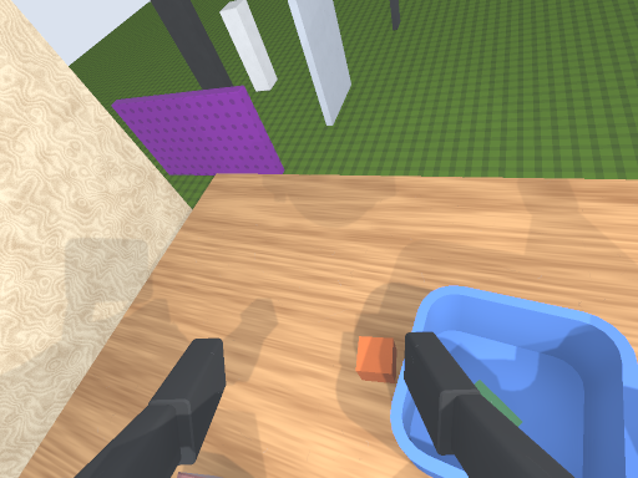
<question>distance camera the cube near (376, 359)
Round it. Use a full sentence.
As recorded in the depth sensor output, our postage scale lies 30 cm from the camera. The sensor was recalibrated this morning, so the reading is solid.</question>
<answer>The distance from the camera to the cube near (376, 359) is 26 cm.</answer>
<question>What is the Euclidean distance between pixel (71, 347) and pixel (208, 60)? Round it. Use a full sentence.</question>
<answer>From pixel (71, 347) to pixel (208, 60) it is 175 cm.</answer>
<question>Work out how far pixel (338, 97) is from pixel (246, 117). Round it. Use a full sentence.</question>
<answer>Taking depth into account, pixel (338, 97) and pixel (246, 117) are 62 cm apart.</answer>
